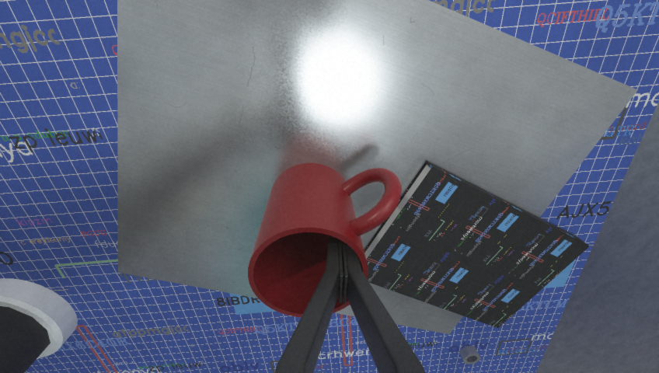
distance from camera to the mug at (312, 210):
6.1 inches
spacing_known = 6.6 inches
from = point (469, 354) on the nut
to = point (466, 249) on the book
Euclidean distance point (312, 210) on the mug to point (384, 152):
3.6 inches
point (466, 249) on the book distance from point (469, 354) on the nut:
6.6 inches
